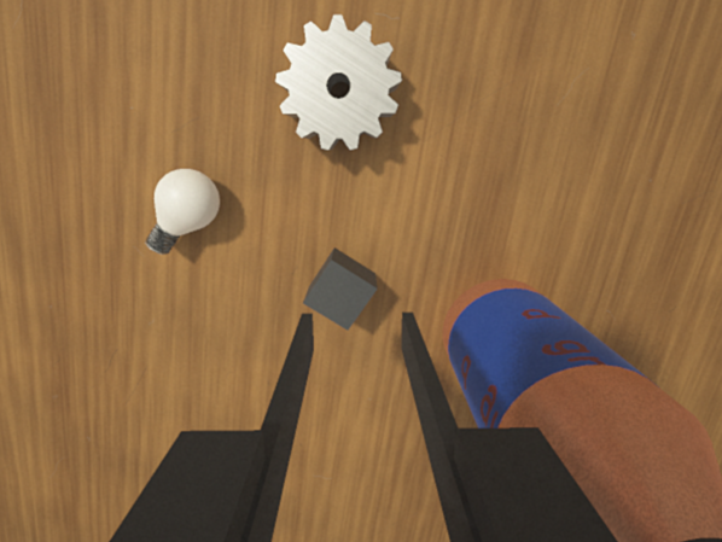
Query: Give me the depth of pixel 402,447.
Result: 24 centimeters.
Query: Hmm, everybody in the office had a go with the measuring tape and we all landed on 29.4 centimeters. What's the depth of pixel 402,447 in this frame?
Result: 29.4 centimeters.
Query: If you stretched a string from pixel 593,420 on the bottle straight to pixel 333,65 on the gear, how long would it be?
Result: 18.2 centimeters.
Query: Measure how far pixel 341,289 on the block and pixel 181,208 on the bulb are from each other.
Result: 9.4 centimeters.
